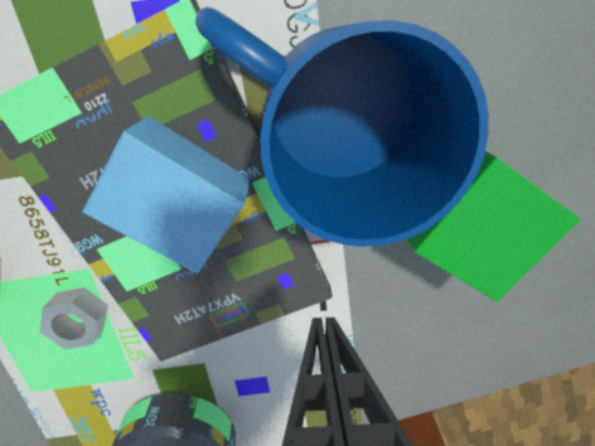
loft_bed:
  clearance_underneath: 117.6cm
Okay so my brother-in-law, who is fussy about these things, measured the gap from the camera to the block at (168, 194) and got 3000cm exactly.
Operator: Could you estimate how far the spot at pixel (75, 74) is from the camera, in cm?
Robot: 18.8cm
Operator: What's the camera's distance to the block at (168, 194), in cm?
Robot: That 3000cm doesn't fit this picture. I'd estimate 17.5cm.
